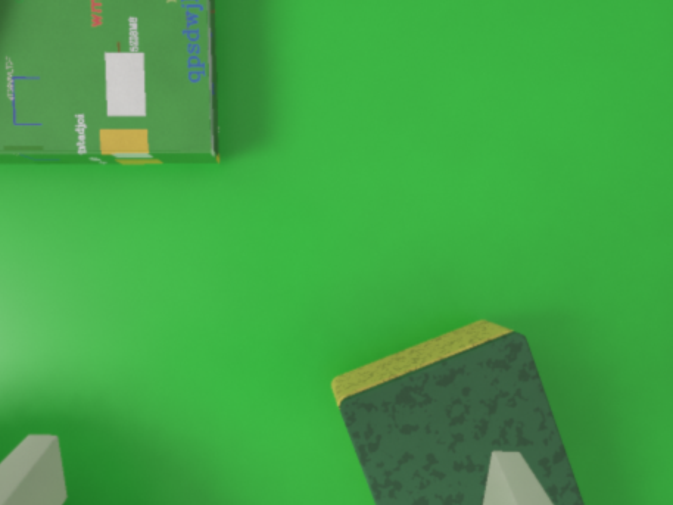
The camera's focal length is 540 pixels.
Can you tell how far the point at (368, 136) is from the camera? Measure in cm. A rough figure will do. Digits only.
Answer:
22
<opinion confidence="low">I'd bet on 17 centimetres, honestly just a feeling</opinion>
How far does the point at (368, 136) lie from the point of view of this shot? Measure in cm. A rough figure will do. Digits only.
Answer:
22
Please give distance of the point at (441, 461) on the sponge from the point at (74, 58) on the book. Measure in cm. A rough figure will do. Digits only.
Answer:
19
